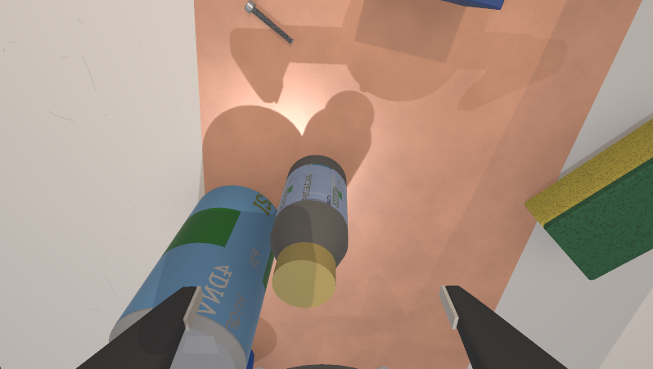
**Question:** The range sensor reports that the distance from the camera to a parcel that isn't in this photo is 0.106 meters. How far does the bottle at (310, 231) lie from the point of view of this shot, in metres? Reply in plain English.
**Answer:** I'd estimate 0.176 meters.

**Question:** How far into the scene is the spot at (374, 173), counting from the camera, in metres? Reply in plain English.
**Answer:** Close to 0.252 meters.

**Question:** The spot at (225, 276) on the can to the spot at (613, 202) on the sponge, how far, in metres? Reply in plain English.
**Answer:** The distance is about 0.232 meters.

